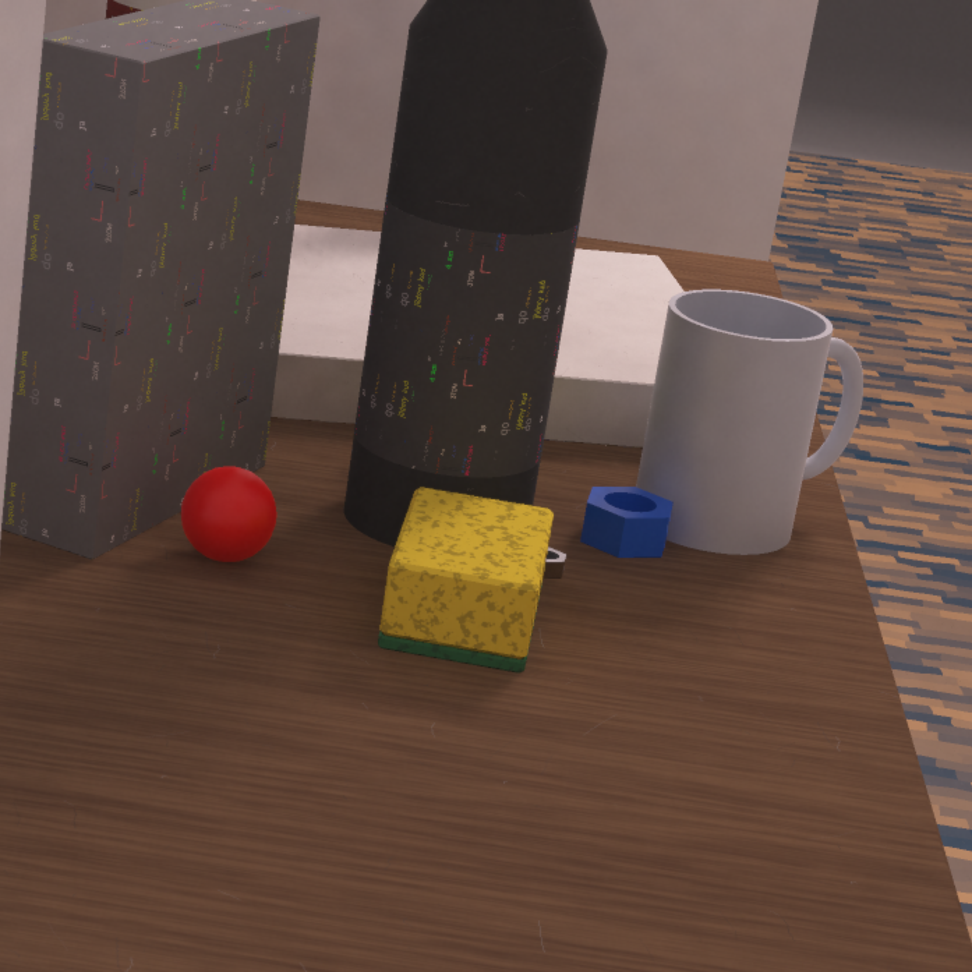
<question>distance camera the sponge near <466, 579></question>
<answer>The sponge near <466, 579> sits about 1111 mm away.</answer>
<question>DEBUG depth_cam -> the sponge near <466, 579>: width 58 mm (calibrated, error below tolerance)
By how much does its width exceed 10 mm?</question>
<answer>That would be 48 mm.</answer>
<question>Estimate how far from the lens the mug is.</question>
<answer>That's 1143 mm.</answer>
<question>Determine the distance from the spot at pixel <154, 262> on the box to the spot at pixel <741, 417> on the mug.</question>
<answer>It comes to 269 mm.</answer>
